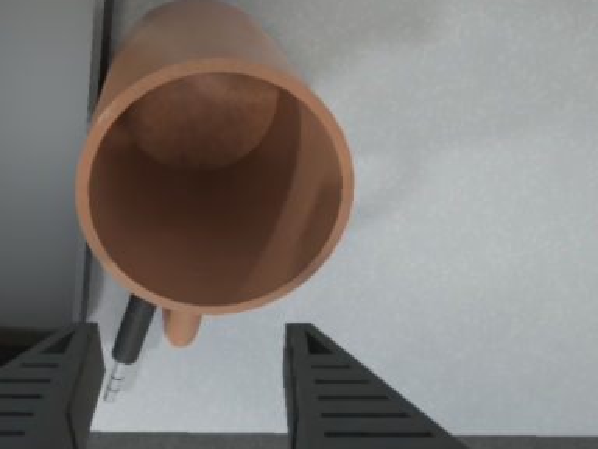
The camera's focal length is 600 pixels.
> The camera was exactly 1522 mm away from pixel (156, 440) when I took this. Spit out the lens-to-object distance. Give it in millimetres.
The camera is 1522 mm from pixel (156, 440).
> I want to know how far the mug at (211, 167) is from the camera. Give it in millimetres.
Depth: 248 mm.
